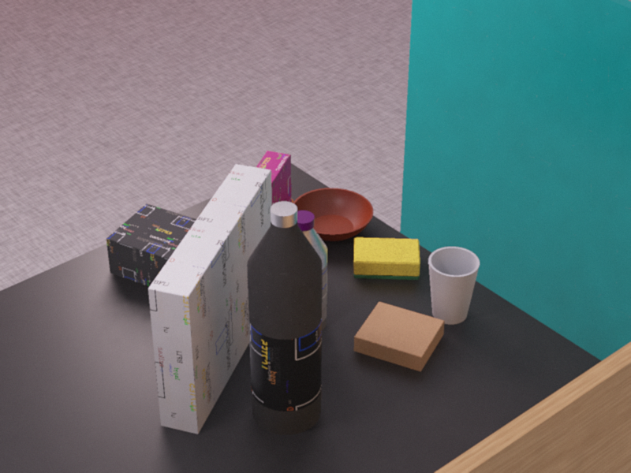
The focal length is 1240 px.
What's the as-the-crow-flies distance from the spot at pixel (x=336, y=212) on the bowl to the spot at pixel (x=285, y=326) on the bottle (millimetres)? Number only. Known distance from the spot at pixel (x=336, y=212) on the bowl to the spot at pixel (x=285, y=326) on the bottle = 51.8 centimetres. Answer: 518
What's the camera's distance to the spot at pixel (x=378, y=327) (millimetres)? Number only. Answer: 1683
